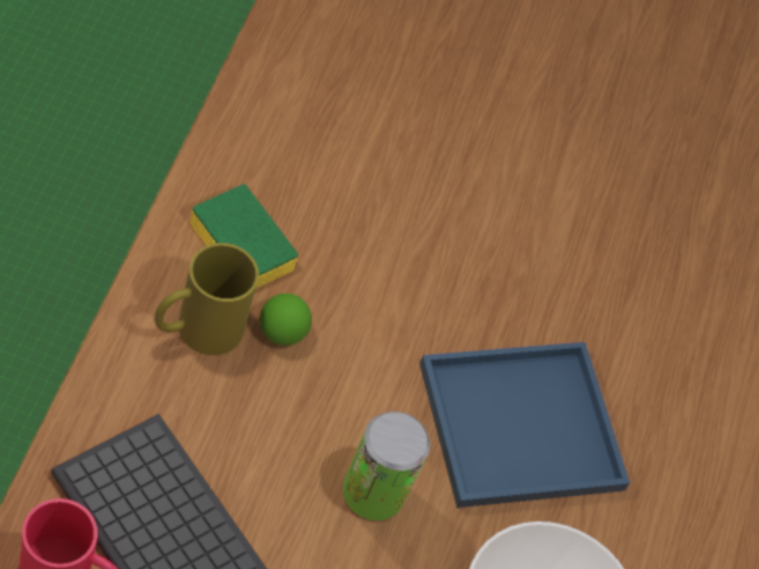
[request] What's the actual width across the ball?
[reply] 0.05 m
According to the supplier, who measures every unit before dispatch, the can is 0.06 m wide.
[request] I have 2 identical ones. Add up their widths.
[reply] 0.12 m
